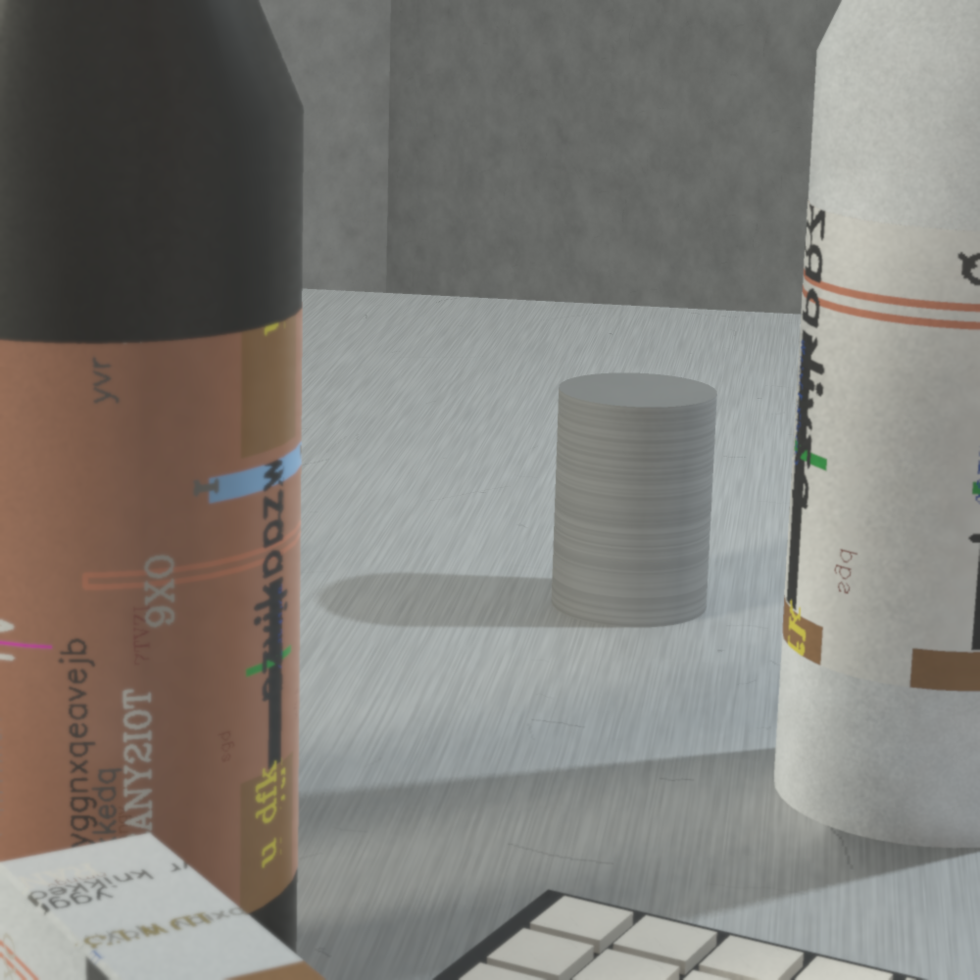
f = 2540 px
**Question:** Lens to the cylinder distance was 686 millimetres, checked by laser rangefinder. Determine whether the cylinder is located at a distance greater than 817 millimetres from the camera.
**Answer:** no

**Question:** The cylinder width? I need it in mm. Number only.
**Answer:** 43

